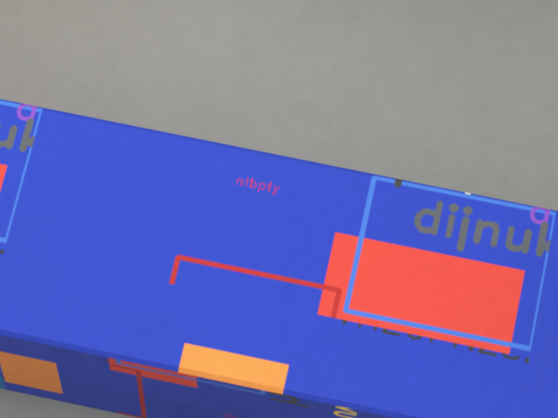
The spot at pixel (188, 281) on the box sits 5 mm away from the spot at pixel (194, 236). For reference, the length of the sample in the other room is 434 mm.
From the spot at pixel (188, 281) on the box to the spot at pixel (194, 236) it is 5 mm.
